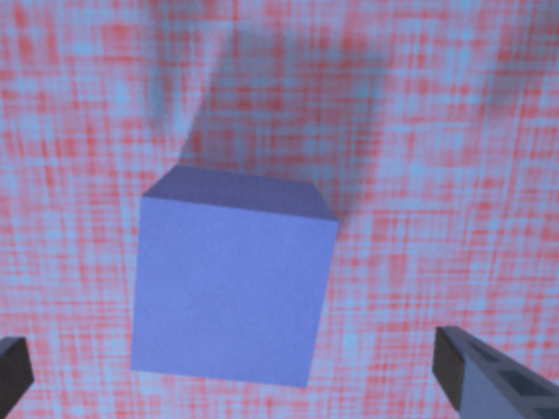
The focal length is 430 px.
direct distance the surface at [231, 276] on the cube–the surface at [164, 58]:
81mm
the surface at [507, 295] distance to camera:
178mm
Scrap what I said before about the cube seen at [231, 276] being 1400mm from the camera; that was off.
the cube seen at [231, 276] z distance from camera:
114mm
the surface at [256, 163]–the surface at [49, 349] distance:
114mm
